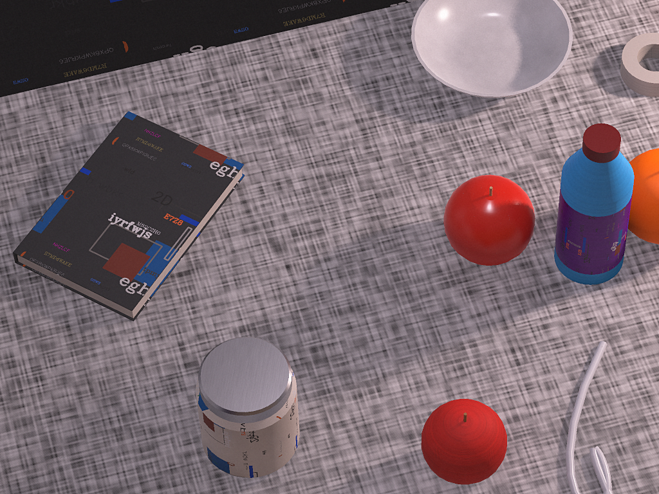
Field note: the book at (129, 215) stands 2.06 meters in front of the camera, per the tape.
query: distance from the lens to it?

Measured from the camera, the book at (129, 215) is 2.06 meters away.

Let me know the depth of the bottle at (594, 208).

Measured from the camera, the bottle at (594, 208) is 1.94 meters away.

